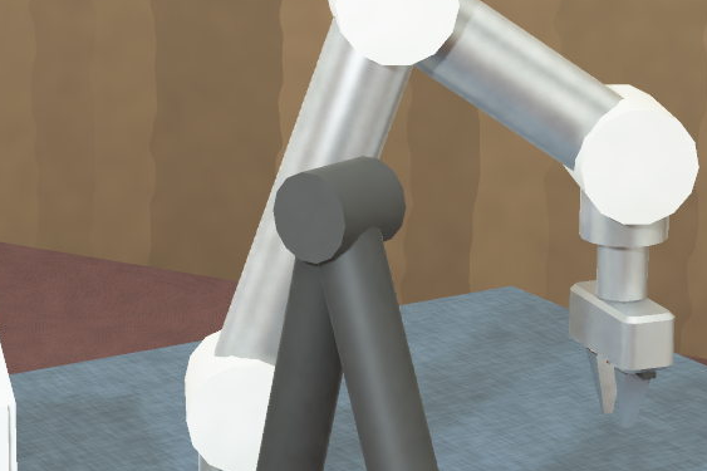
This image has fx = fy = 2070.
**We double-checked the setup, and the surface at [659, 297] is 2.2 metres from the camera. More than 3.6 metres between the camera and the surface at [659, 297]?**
No.

